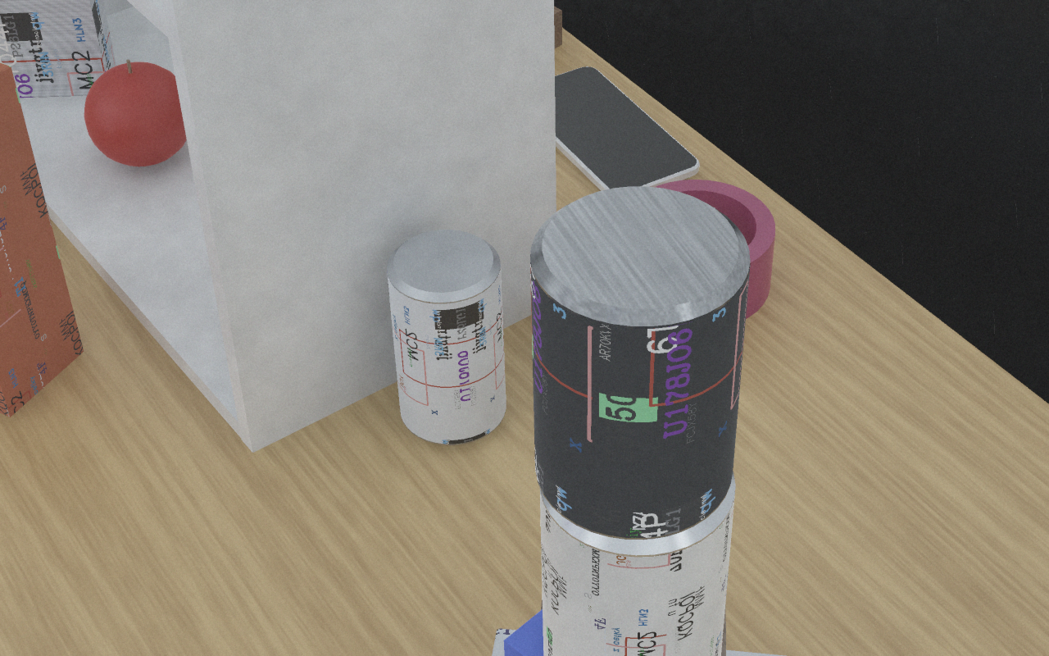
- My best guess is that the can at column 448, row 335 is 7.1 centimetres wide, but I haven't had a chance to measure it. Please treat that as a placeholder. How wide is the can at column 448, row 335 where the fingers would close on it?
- 6.4 centimetres
